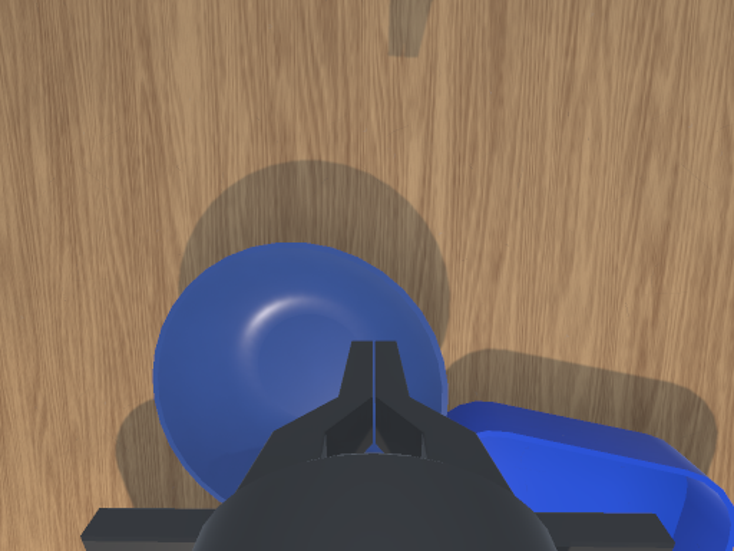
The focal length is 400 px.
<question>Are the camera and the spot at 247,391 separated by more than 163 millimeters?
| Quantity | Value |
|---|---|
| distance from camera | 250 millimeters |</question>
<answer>Yes.</answer>
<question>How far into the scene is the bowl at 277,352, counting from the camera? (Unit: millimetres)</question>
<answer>About 246 millimeters.</answer>
